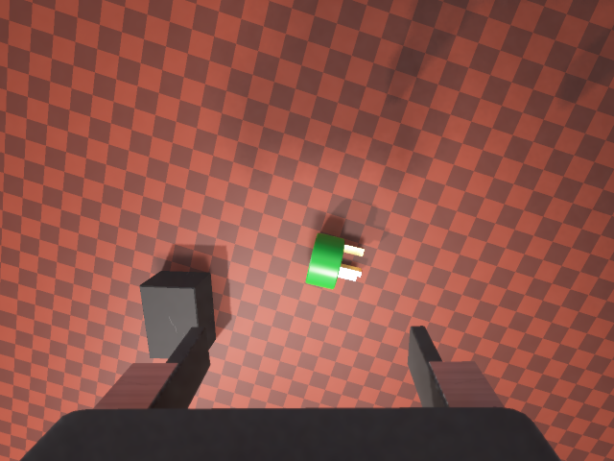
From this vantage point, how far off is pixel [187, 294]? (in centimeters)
25.5
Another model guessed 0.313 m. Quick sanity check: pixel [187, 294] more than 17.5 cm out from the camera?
yes
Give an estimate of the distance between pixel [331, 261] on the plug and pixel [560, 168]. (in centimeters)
18.9
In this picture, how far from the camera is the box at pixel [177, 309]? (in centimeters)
25.9
